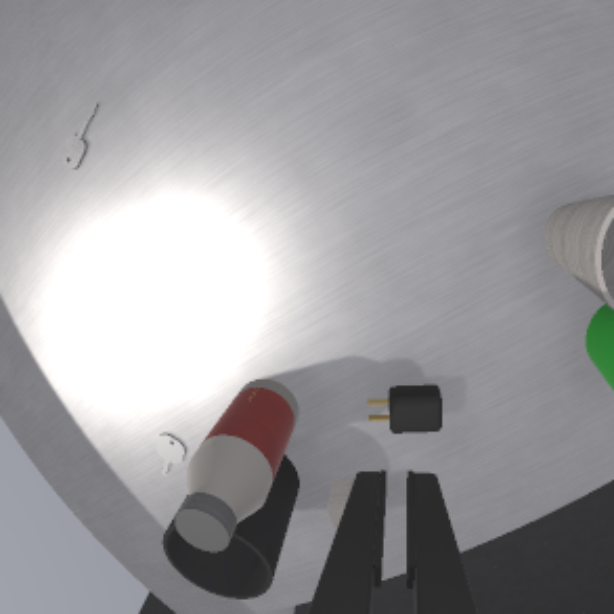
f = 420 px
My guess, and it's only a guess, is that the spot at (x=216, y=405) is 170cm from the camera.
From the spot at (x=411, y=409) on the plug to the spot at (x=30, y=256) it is 35cm.
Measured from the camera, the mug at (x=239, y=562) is 28cm away.
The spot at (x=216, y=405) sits 32cm from the camera.
